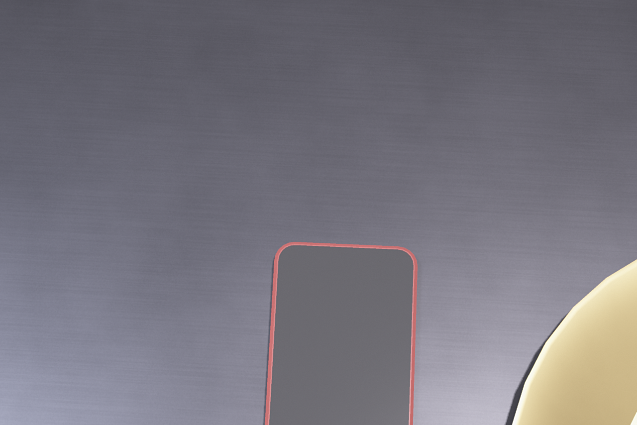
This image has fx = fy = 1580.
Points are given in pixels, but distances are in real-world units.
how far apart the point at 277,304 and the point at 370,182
About 79 millimetres.
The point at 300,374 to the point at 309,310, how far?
About 32 millimetres.
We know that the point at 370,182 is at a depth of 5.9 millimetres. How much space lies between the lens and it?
That 5.9 millimetres doesn't fit this picture. I'd estimate 780 millimetres.
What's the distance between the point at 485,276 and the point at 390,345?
About 59 millimetres.
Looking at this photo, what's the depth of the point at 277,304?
About 754 millimetres.
